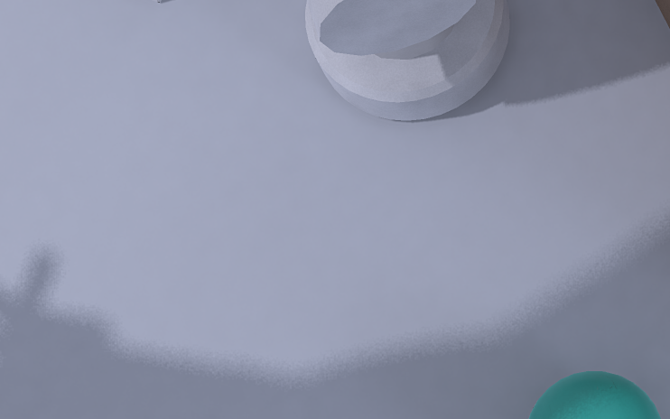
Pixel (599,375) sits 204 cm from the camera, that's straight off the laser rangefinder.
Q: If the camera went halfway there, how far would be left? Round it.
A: 102 cm
